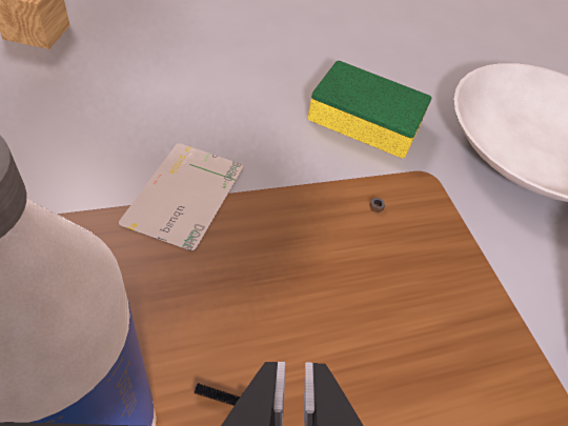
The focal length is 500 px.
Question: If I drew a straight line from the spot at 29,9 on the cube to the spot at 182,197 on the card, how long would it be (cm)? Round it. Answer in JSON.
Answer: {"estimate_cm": 21}

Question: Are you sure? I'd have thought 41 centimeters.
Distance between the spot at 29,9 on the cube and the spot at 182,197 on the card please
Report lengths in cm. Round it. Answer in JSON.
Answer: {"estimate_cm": 21}

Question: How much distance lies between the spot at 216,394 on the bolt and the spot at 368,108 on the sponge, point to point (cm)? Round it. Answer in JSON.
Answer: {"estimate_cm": 24}

